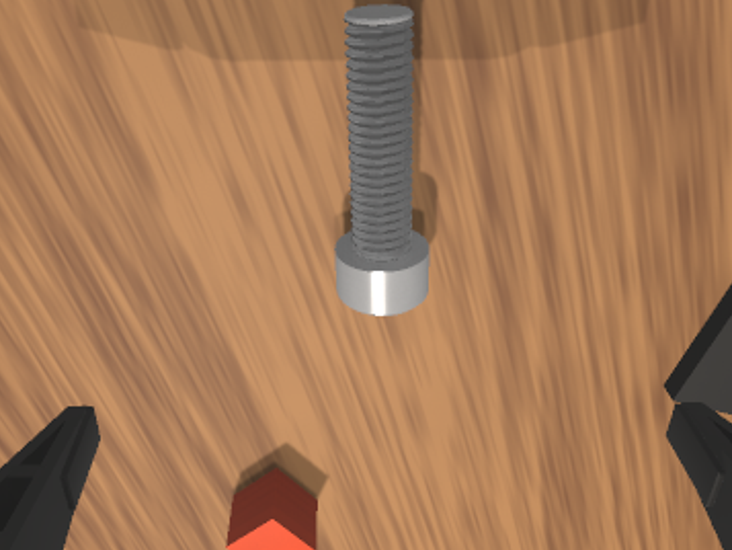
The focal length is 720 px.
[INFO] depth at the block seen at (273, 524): 0.29 m
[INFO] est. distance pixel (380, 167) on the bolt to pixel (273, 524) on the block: 0.16 m
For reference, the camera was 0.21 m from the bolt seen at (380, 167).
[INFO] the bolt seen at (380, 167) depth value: 0.21 m
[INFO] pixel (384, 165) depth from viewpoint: 0.21 m
